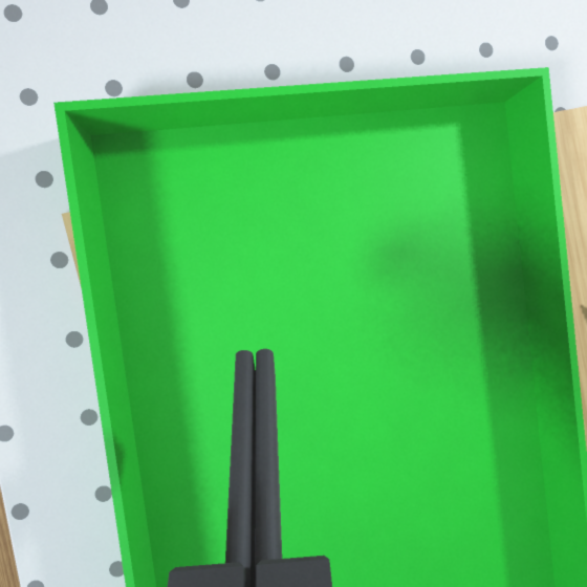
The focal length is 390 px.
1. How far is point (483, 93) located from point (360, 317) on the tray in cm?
13.2 centimeters.
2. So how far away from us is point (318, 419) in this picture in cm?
21.1 centimeters.
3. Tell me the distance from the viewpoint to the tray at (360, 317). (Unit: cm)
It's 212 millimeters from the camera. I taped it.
21.2 centimeters.
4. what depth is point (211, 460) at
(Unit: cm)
20.5 centimeters.
